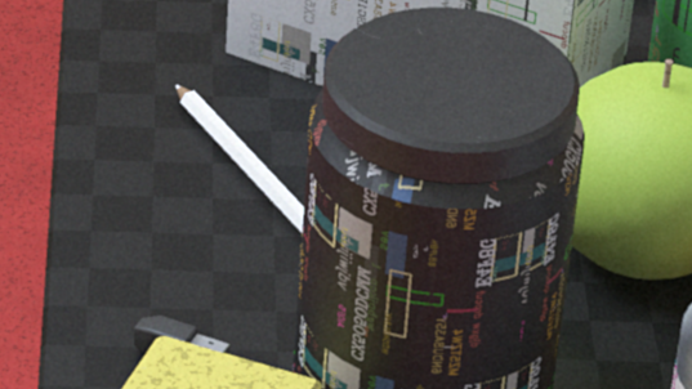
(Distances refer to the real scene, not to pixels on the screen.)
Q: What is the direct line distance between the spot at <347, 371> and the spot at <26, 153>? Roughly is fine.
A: 67 inches
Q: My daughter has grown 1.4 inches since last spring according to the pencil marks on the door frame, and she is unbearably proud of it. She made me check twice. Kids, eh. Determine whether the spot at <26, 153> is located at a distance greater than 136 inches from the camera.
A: no
